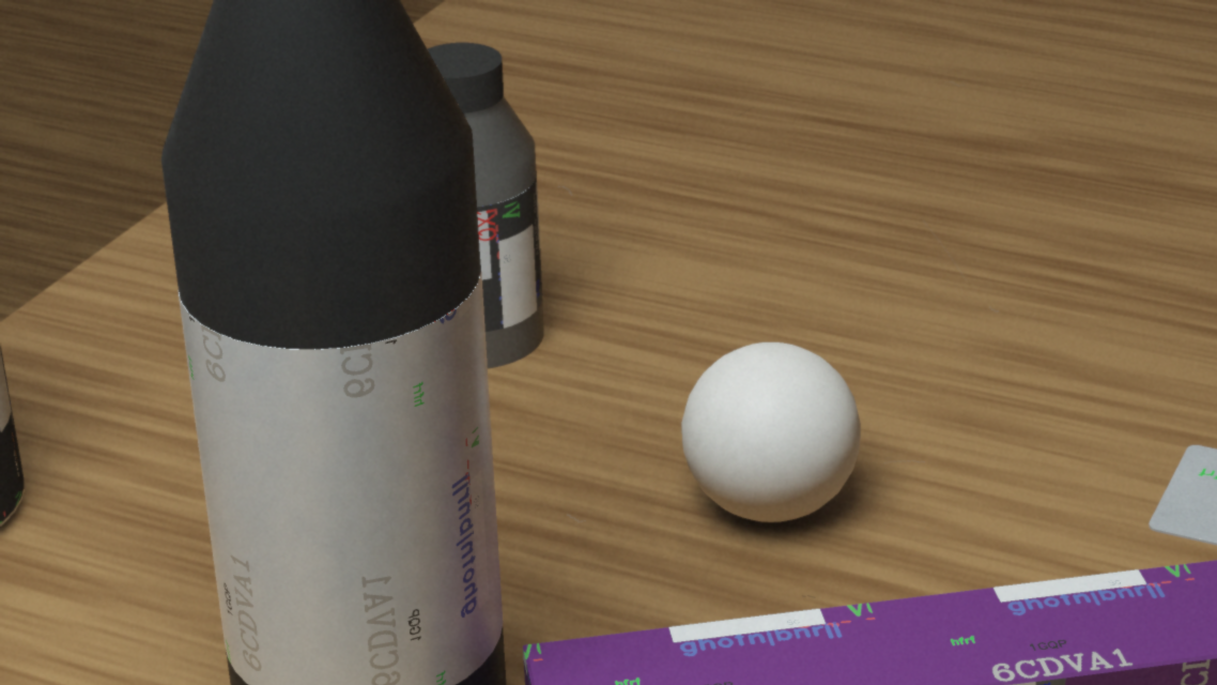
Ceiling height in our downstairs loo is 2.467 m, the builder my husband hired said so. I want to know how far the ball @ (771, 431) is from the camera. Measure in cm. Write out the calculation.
Actual size ≈ 5.5 cm
Endpoints: (682, 432), (860, 432)
Size in the image = 860 - 682 = 178 px
Focal length ≈ 2520 px
Depth = focal length × actual size / size in the image = 2520 × 5.5 / 178 = 77.9 cm
